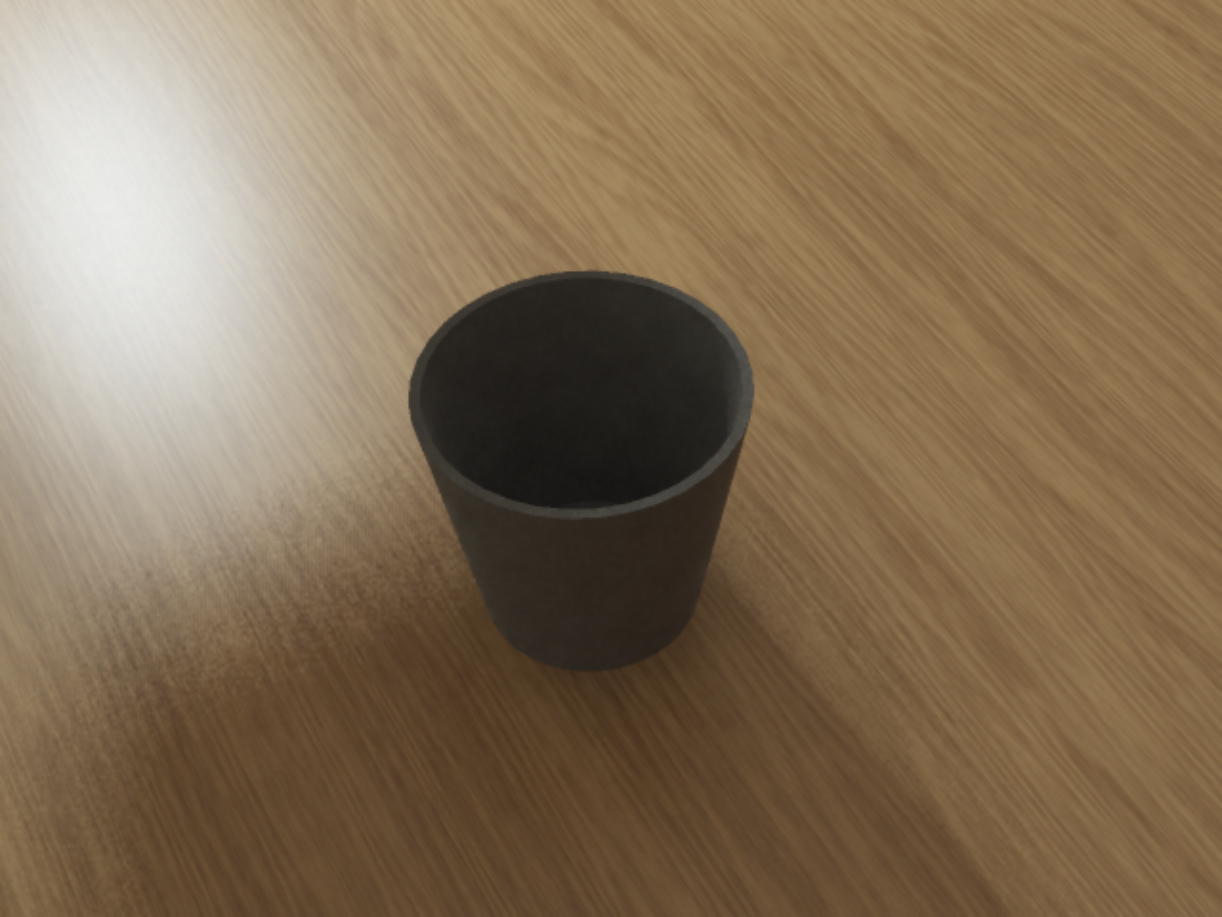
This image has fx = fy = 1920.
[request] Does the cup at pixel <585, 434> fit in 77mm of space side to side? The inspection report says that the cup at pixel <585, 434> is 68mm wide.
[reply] yes
